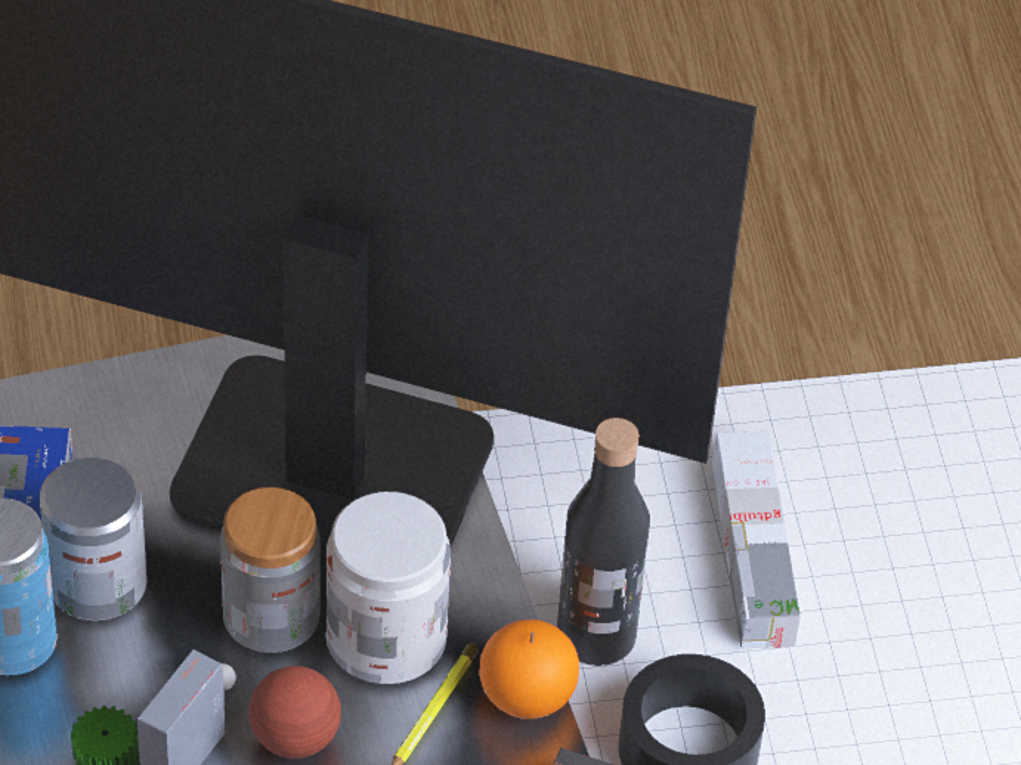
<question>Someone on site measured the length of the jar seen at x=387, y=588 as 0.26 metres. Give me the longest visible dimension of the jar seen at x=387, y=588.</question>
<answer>0.26 metres end to end.</answer>
